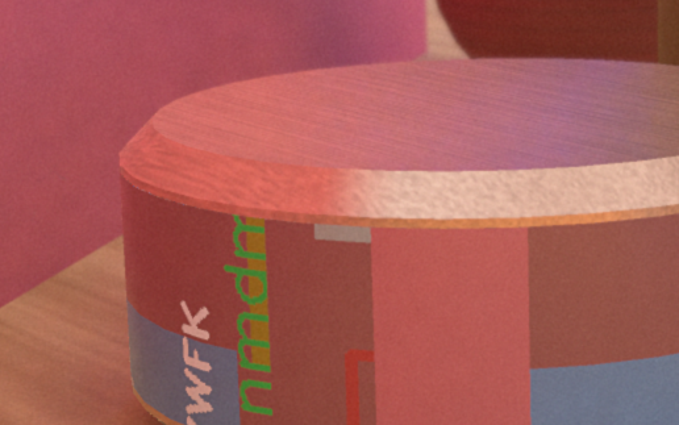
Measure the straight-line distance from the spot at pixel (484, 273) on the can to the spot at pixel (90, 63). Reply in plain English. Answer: I'd say 5.4 inches.
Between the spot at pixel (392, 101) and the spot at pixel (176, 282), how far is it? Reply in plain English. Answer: That's roughly 1.6 inches.
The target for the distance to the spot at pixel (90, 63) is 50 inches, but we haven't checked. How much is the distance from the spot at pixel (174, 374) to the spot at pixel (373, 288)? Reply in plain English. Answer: They're about 1.2 inches apart.
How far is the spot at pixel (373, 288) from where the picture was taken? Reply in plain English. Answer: 8.9 inches from the camera.
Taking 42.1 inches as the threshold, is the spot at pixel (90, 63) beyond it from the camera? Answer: no
